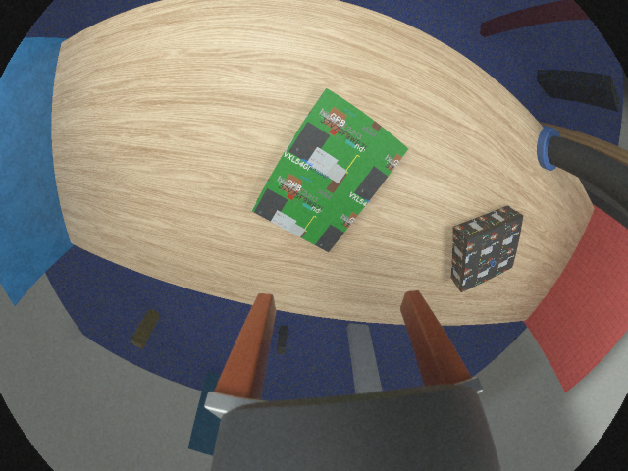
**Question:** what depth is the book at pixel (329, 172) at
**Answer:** 0.264 metres

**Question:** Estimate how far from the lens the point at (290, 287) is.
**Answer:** 0.383 metres

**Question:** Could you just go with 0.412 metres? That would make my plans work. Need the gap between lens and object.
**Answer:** 0.383 metres

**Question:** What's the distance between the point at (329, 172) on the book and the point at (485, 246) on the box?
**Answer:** 0.289 metres

